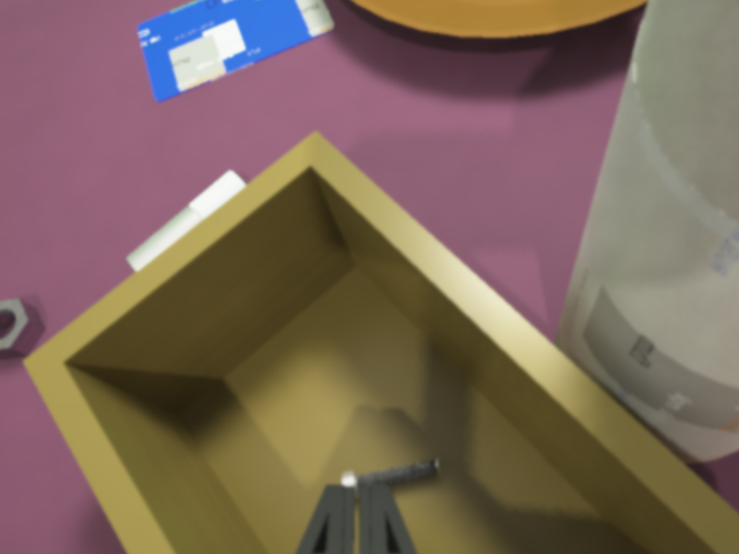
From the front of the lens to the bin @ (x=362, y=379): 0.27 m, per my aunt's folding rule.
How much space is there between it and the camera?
Using the given value, 0.27 m.
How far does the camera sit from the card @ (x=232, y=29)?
0.386 m.
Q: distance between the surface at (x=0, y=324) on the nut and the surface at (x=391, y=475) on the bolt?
0.22 m
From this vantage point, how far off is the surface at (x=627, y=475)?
0.164 m from the camera.
